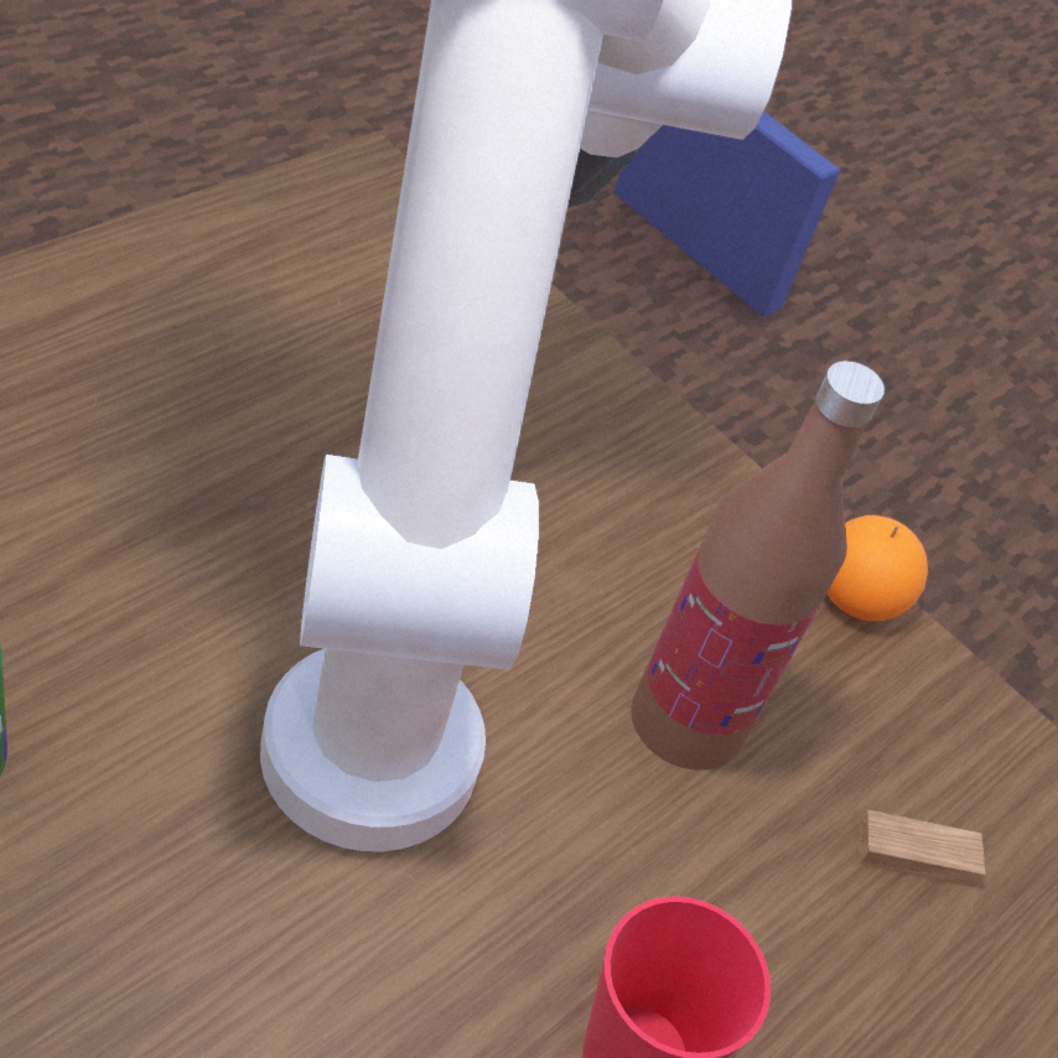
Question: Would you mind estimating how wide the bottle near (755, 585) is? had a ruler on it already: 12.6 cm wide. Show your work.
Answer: Real size = 12.6 cm (given)
Answer: 12.6 cm
